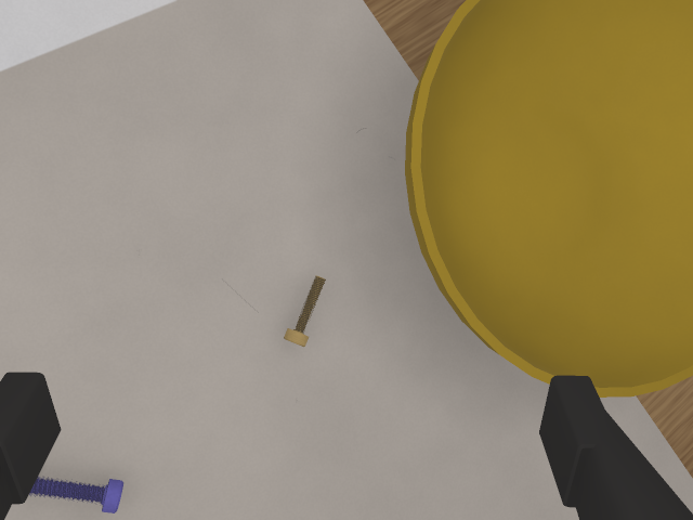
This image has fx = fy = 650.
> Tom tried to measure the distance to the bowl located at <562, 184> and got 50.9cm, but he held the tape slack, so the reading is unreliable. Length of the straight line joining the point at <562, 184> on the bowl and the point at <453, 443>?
10.4cm
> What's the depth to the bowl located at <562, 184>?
24.5cm
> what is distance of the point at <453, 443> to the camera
23.3cm
